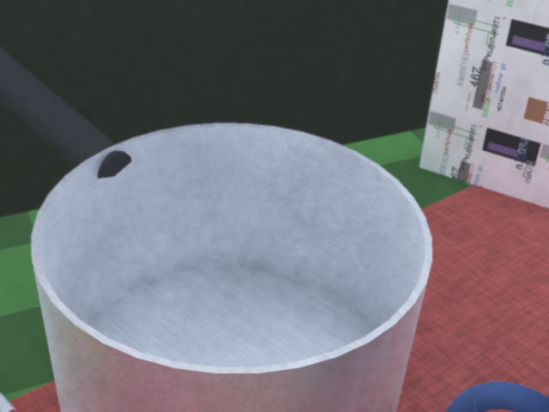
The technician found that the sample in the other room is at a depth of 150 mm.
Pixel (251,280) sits 484 mm from the camera.
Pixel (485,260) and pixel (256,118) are 510 mm apart.
